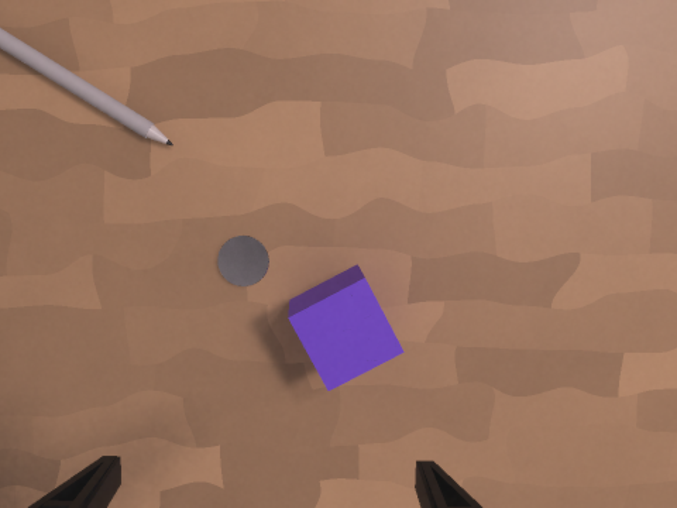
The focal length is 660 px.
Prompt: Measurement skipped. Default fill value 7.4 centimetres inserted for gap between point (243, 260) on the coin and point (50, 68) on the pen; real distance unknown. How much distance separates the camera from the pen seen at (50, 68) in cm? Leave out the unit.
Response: 27.4

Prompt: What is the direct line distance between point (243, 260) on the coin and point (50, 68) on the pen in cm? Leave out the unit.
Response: 11.5

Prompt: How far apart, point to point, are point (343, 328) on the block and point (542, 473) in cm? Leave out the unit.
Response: 13.3

